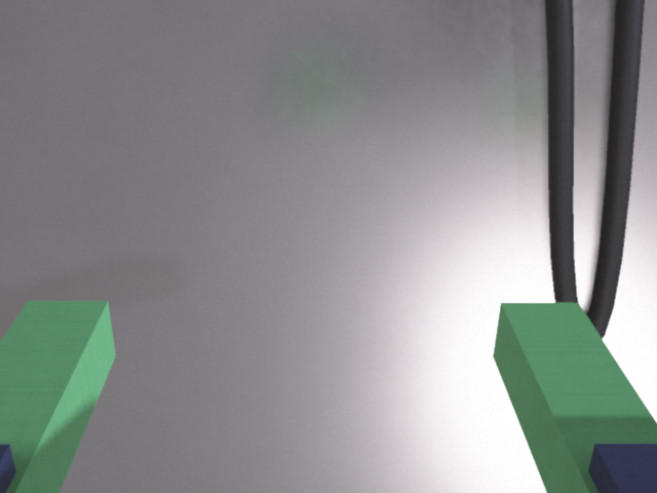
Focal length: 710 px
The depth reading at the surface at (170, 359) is 21 cm.
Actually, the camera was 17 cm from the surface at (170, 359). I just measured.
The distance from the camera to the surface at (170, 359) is 17 cm.
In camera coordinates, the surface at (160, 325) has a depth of 17 cm.
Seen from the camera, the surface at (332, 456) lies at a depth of 17 cm.
